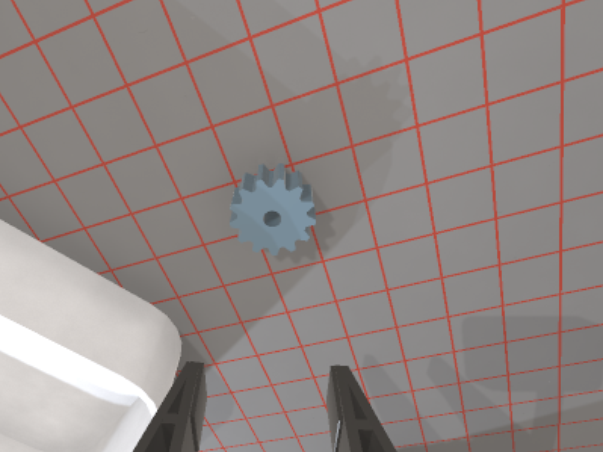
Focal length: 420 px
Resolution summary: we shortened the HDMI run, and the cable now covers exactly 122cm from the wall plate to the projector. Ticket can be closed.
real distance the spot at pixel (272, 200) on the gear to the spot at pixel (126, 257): 12cm
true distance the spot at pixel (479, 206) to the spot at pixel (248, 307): 16cm
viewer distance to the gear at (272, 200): 23cm
